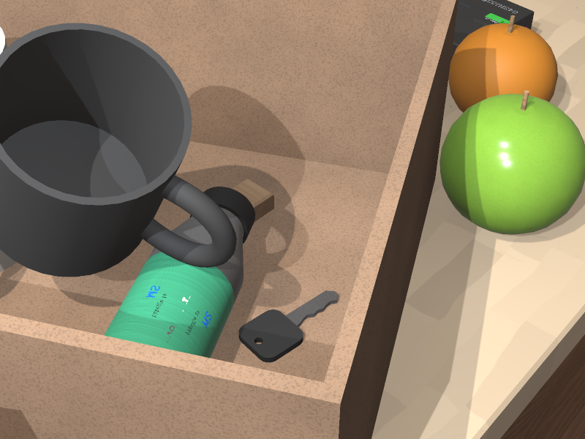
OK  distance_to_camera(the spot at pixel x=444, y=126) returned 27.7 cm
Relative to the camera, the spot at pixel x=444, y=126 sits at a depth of 27.7 cm.
